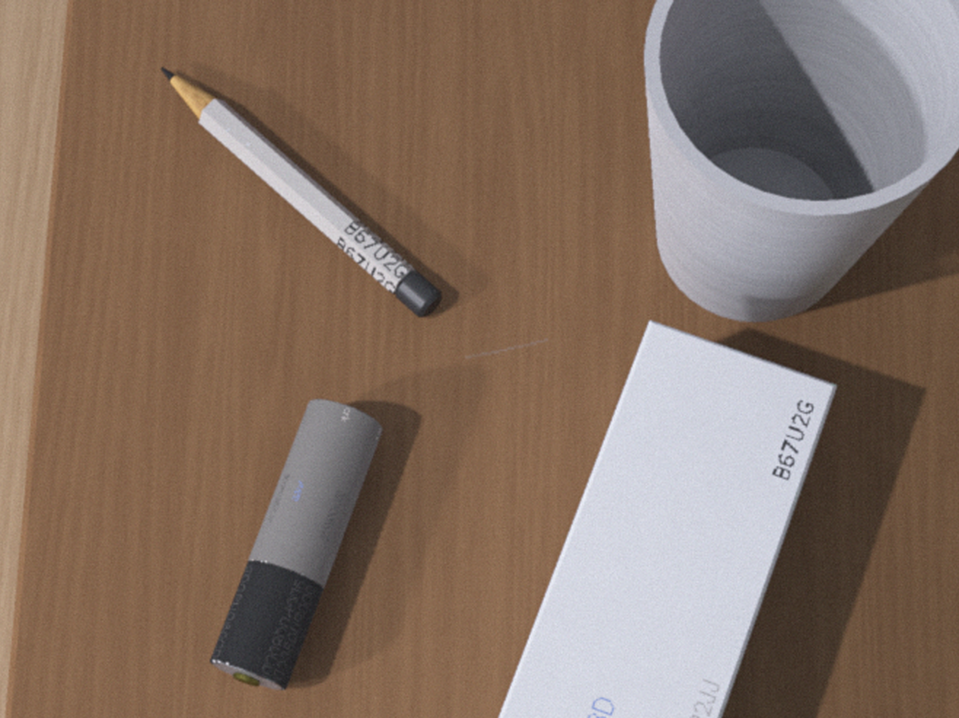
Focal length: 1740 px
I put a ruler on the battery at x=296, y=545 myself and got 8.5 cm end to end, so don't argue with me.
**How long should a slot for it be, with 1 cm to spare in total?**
9.5 cm.

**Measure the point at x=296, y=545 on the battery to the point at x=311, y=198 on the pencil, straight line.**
11.4 cm.

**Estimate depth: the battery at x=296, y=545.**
49.5 cm.

